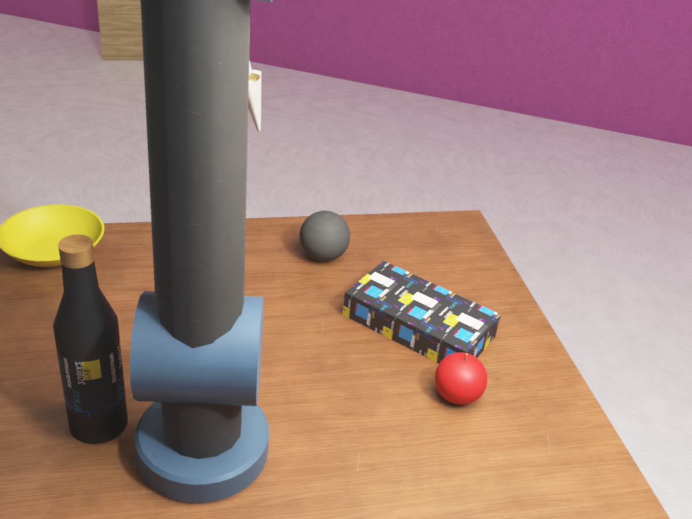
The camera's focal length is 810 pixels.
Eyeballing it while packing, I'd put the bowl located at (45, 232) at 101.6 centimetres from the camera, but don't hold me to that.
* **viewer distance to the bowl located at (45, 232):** 112.8 centimetres
